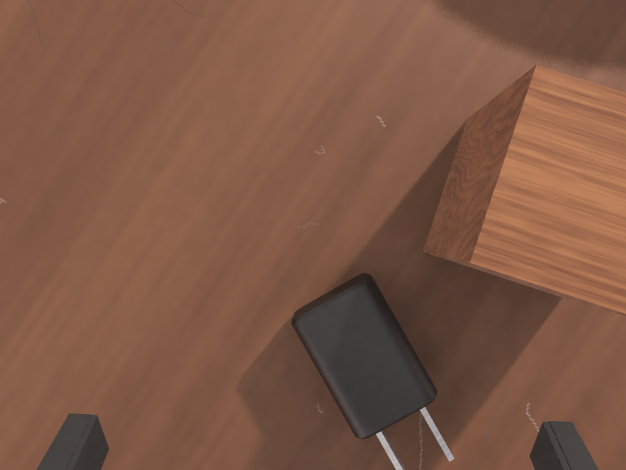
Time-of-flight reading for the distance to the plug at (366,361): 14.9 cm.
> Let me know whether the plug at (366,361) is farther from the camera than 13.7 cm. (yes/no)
yes
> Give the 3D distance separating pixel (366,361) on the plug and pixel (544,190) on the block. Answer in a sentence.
Going straight from pixel (366,361) on the plug to pixel (544,190) on the block covers 7.1 cm.
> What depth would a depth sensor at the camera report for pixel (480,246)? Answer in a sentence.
Relative to the camera, pixel (480,246) sits at a depth of 11.4 cm.
